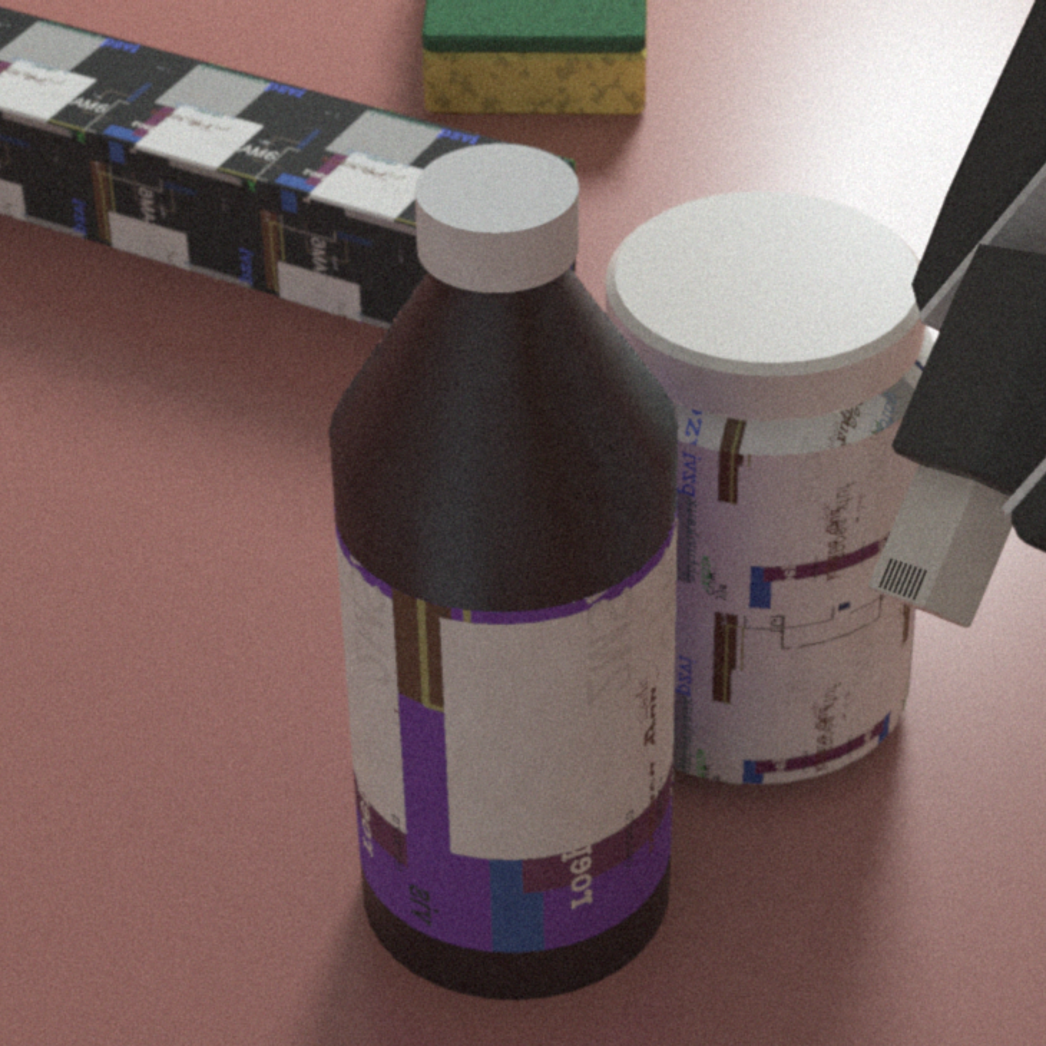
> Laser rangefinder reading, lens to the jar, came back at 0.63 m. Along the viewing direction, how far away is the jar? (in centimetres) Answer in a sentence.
It's 63 cm away.
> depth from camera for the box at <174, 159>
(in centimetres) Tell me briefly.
83.8 cm from the camera.
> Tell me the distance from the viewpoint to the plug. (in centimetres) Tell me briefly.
32.2 cm.
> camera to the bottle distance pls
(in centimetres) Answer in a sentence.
The camera is 57.5 cm from the bottle.
